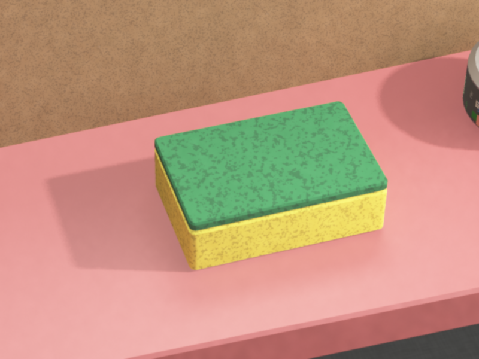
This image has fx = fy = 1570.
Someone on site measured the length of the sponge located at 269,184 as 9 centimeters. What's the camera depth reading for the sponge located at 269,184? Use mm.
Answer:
~635 millimeters
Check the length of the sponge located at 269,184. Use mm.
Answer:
90 millimeters
